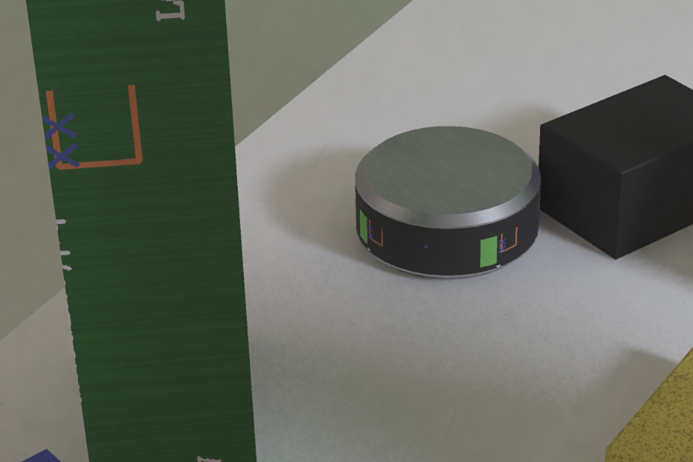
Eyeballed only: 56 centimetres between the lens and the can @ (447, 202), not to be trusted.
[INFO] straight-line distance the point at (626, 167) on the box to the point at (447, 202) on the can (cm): 8
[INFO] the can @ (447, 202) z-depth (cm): 79
